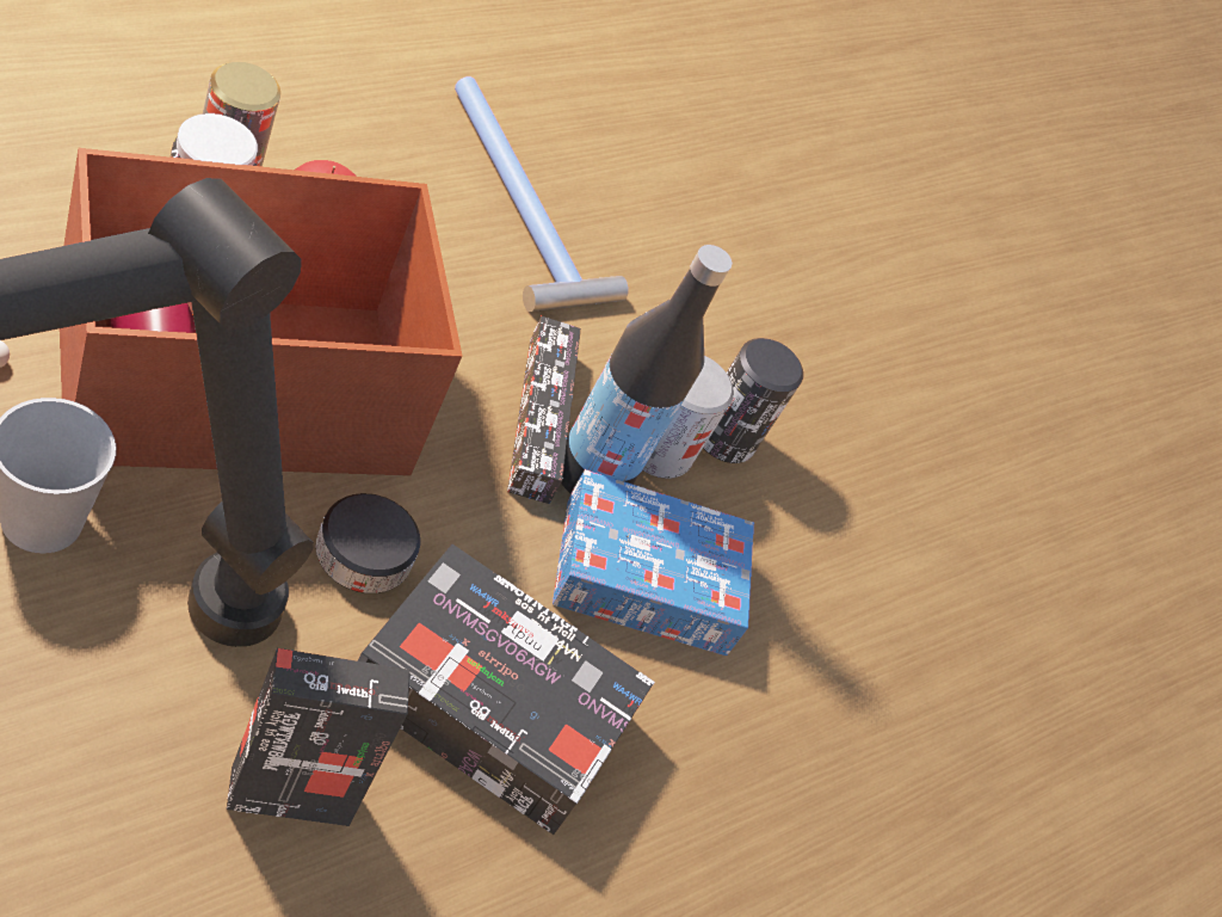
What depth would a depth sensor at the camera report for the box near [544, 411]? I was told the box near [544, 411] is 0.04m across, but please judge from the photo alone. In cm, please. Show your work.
Physical size ≈ 4.6 cm
Edges: (521, 406), (569, 413)
Size in pixels = sqrt((569 - 521)^2 + (413 - 406)^2) = 49 px
Focal length ≈ 1690 px
Depth = focal length * physical size / size in pixels = 1690 * 4.6 / 49 = 158.7 cm
